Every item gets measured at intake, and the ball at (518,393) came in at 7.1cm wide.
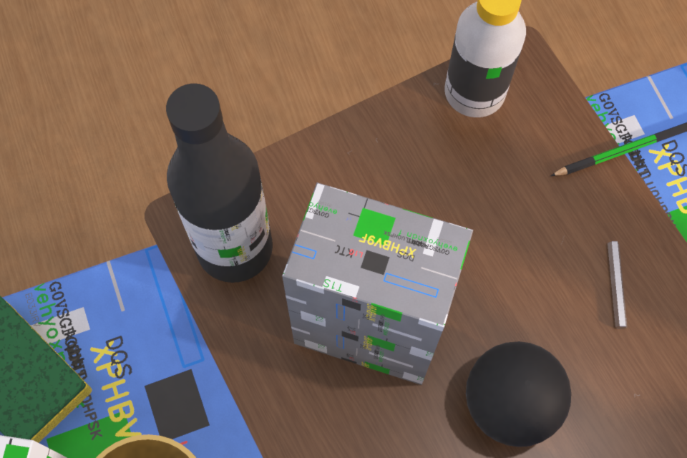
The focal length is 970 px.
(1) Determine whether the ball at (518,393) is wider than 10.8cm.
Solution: No.
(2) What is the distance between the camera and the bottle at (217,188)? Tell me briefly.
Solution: The camera is 60.6cm from the bottle at (217,188).
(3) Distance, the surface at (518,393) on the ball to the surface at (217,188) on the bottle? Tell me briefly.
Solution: Straight line: 24.3cm.
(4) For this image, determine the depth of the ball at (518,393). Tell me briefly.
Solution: Depth: 65.3cm.
